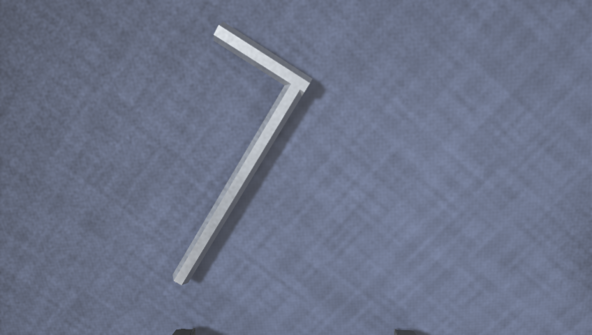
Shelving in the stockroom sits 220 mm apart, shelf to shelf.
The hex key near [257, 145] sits 109 mm from the camera.
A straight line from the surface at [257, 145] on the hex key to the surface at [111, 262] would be 72 mm long.
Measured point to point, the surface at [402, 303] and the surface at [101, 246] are 112 mm apart.
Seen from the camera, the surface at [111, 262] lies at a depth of 127 mm.
